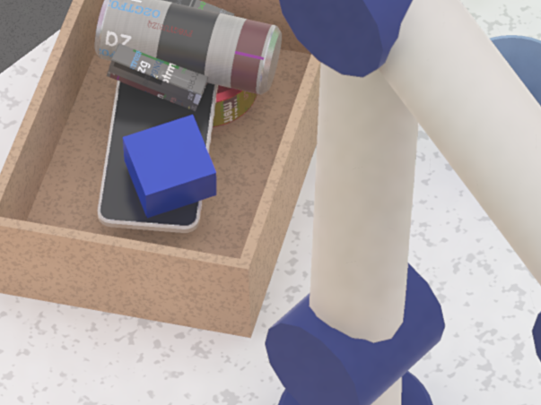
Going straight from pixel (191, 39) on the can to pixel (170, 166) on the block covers 11cm.
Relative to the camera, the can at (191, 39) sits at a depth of 266cm.
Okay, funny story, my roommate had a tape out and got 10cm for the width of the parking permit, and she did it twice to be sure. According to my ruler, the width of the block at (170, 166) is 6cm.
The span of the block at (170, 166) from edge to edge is 6cm.
